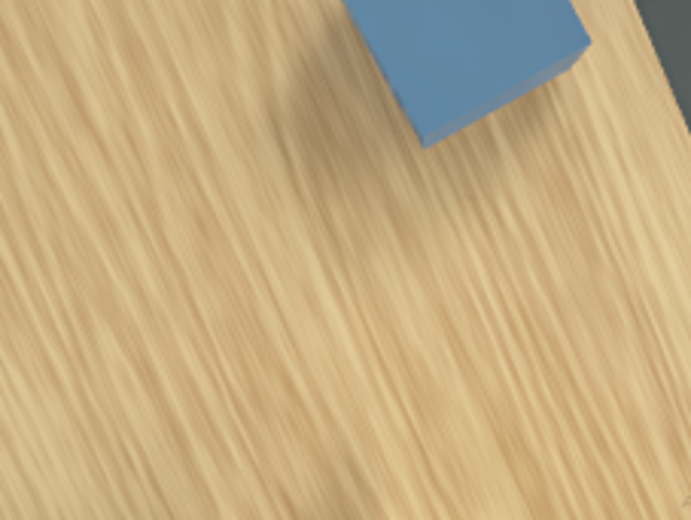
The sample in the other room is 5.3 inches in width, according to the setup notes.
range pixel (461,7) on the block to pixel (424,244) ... 2 inches
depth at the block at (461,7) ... 7.6 inches
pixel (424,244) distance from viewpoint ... 8.9 inches
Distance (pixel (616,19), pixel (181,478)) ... 4.7 inches
